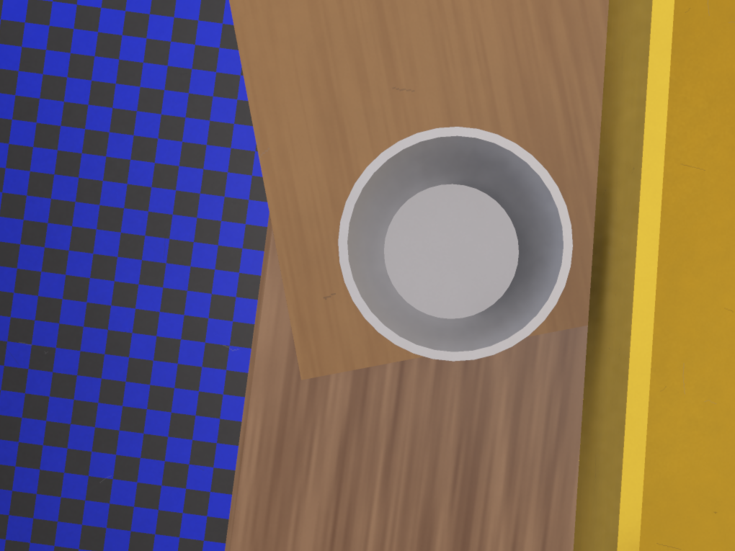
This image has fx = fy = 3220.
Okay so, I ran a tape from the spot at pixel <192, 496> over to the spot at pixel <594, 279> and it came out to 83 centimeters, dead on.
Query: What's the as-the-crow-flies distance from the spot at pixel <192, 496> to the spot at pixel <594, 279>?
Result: 83 centimeters
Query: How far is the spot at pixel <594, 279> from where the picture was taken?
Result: 112.4 centimeters
